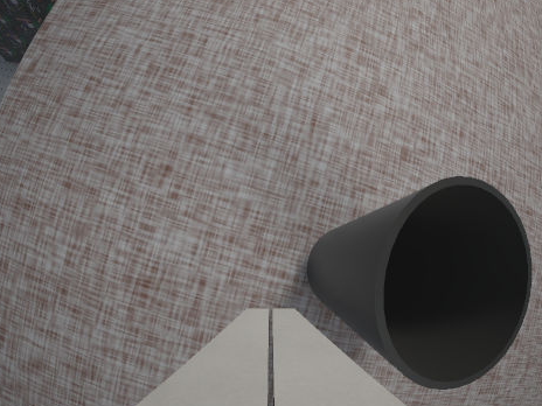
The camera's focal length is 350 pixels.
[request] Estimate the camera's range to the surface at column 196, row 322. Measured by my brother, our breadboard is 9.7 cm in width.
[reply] 19.4 cm
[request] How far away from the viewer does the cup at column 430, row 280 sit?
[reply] 17 cm
